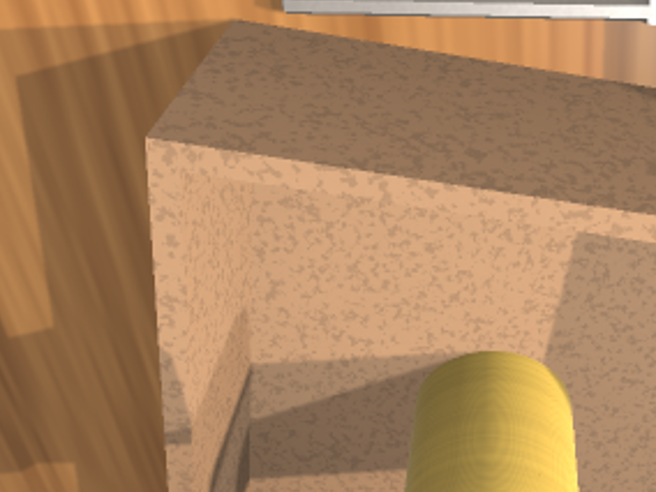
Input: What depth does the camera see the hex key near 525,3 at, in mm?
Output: 142 millimeters
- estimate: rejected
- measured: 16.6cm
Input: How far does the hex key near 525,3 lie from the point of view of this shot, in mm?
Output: 166 millimeters
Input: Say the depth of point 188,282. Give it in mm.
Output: 158 millimeters
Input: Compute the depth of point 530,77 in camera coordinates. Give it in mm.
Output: 173 millimeters
